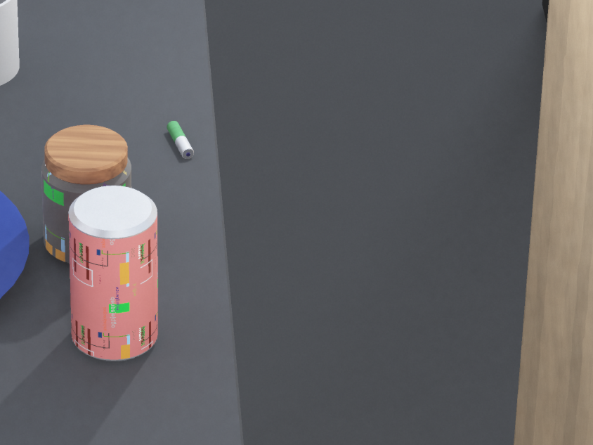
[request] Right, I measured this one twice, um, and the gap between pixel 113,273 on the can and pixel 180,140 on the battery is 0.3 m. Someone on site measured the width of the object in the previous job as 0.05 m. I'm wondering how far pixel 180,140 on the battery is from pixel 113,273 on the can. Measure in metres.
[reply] That's given as 0.3 m.
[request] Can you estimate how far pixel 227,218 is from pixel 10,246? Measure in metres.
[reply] It comes to 1.58 m.
